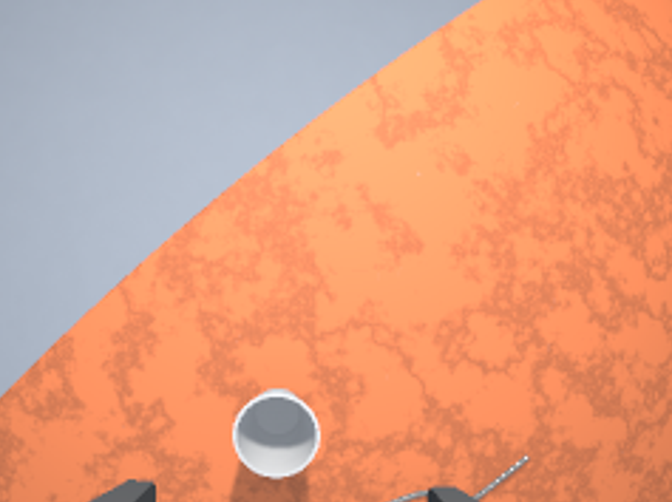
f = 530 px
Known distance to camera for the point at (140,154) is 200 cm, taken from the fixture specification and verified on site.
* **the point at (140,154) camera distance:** 200 cm.
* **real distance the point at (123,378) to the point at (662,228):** 88.1 cm.
